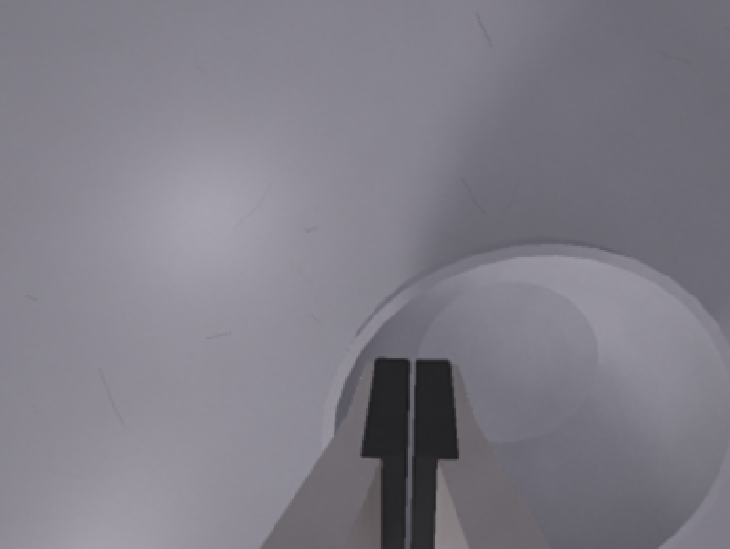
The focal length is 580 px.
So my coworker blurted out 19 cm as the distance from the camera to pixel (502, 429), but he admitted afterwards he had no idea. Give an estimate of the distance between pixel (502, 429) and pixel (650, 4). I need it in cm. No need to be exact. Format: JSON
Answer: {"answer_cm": 14}
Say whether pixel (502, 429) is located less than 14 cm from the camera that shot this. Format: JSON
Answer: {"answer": false}
